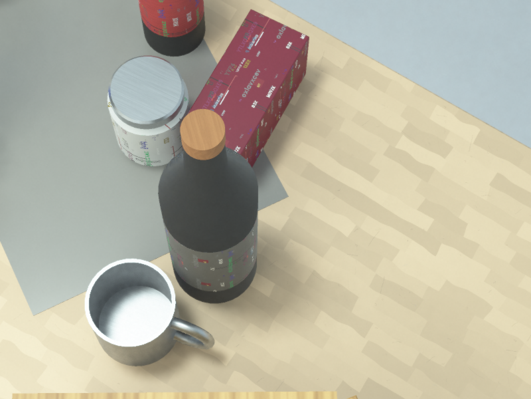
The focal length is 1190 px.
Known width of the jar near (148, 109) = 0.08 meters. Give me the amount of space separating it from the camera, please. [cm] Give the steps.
True size = 8.0 cm (as stated)
Edges: (111, 115), (189, 105)
Size in the image = sqrt((189 - 111)**2 + (115 - 105)**2) = 79 px
Depth = focal length * true size / size in the image = 1190 * 8.0 / 79 = 120.5 cm
